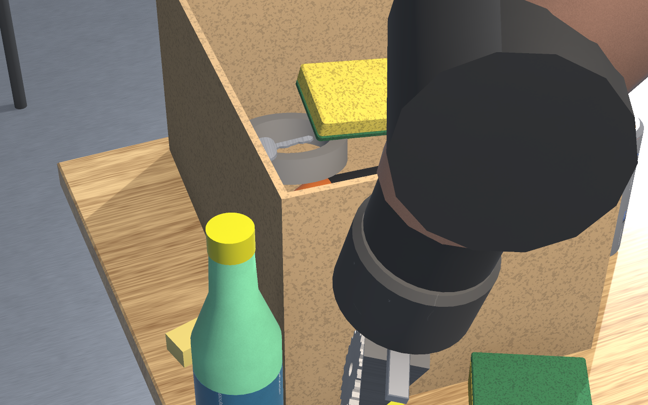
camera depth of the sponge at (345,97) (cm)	107
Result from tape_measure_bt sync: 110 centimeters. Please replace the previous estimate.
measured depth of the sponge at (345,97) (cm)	110
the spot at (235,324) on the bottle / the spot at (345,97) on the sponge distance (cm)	37
